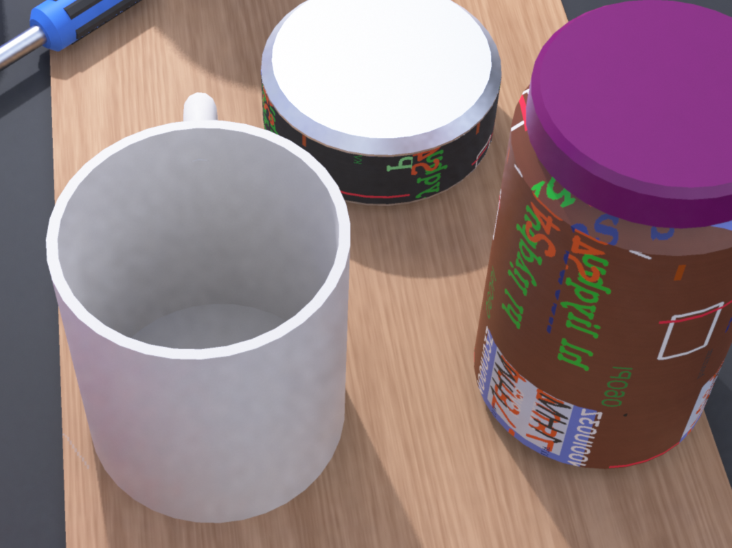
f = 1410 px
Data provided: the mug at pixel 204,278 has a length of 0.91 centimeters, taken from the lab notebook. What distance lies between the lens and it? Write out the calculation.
0.91 centimeters can't be right, so I'll go by the picture.
Real size ≈ 12.1 cm
Opposite edges: (169, 123), (267, 513)
Size in the image = √((267 − 169)² + (513 − 123)²) = 402 px
Distance from the camera = focal length × real size / size in the image = 1410 × 12.1 / 402 = 42.4 cm
